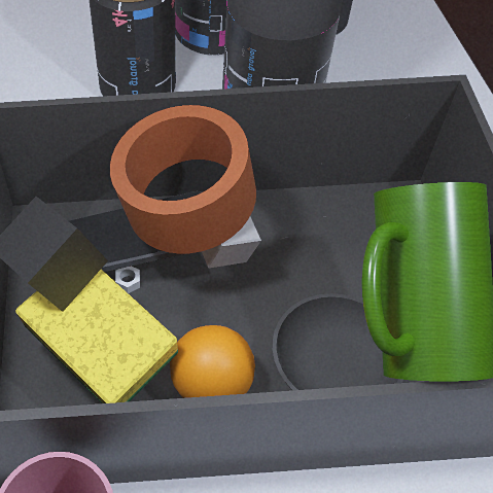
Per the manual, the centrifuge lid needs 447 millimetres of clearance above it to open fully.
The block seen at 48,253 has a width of 47 millimetres.
